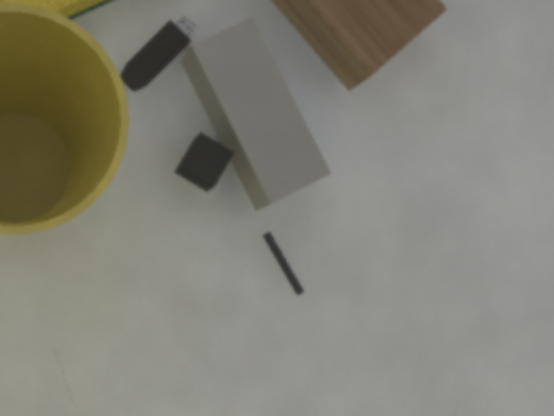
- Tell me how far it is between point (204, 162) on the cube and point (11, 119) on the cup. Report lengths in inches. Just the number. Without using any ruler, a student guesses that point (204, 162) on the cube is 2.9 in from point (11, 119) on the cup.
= 3.6
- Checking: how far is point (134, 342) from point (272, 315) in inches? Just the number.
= 2.6
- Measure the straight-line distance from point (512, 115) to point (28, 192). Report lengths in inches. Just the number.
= 9.6
